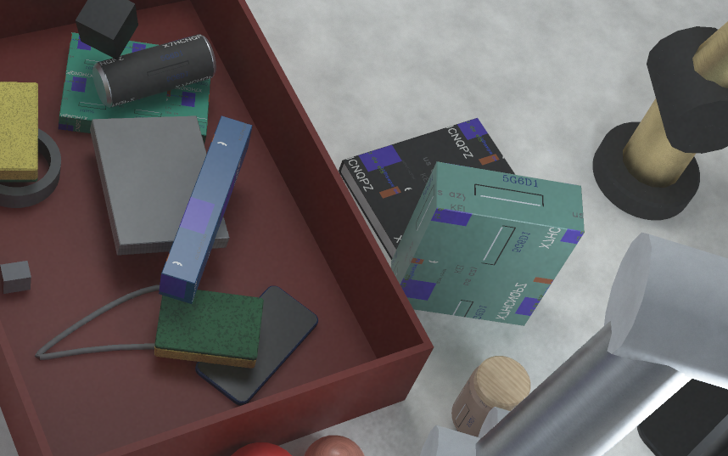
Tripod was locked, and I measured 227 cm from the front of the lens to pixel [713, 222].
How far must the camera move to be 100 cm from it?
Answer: 127 cm
